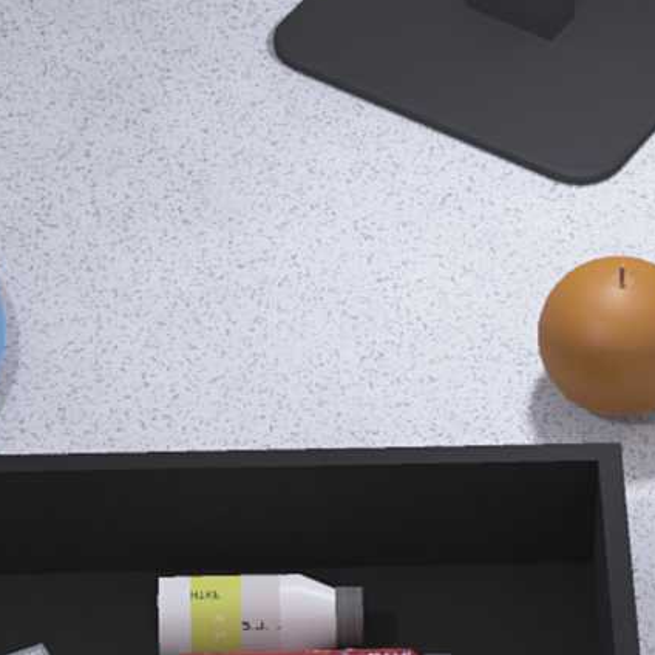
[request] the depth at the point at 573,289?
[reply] 221 cm
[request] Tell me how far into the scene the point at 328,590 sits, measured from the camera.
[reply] 210 cm
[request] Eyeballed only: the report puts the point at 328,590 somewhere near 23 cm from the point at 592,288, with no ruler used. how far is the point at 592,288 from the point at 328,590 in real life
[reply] 22 cm
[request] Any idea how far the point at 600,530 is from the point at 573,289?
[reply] 15 cm
